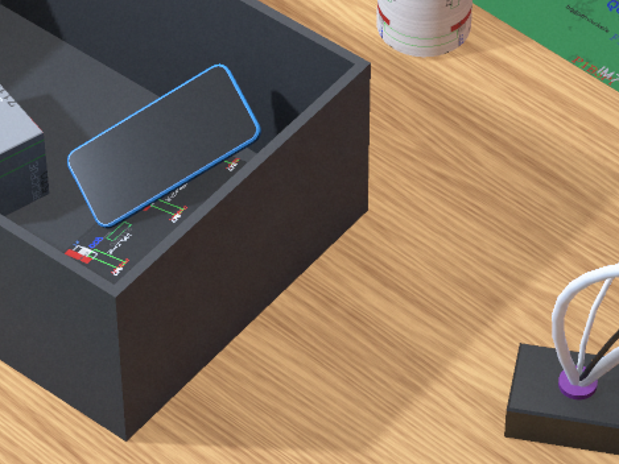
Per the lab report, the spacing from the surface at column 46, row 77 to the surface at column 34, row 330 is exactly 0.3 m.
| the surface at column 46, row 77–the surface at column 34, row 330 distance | 0.3 m |
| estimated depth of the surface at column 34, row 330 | 2 m |
